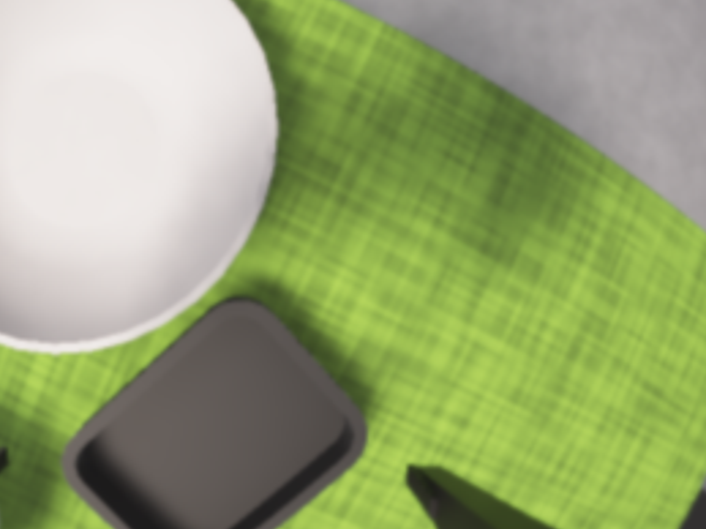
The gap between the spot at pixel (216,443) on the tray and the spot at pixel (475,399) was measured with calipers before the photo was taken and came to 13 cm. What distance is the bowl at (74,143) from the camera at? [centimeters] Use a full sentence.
The camera is separated from the bowl at (74,143) by 24.6 cm.
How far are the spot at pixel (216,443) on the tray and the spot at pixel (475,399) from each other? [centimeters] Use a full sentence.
The 3D distance between the spot at pixel (216,443) on the tray and the spot at pixel (475,399) comes to 13 cm.
